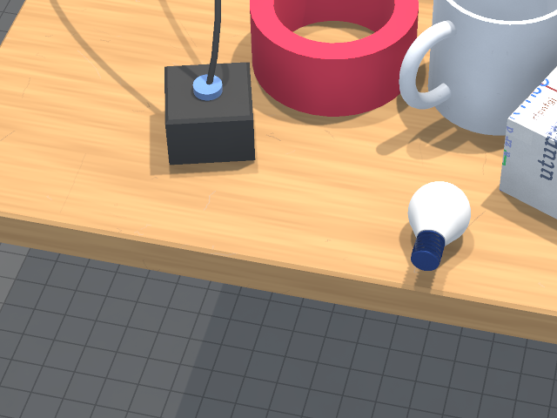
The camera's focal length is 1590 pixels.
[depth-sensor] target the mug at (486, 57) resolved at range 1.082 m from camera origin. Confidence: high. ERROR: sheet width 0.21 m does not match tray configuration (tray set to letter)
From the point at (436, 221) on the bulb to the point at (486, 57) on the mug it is 0.127 m.
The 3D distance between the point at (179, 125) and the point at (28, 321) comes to 1.219 m.
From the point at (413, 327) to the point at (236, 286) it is 0.263 m.
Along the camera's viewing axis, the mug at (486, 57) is 1.082 m out.
